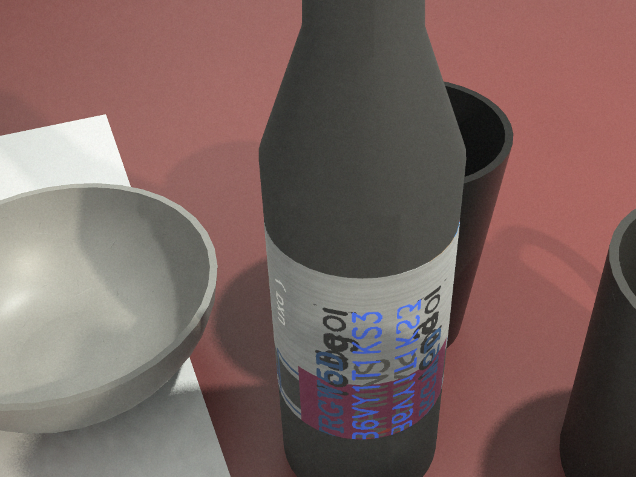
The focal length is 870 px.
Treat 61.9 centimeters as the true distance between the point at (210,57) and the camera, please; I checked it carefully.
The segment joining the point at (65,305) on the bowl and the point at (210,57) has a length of 25.5 centimeters.
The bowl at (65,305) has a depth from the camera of 42.7 centimeters.
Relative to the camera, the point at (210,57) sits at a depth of 61.9 centimeters.
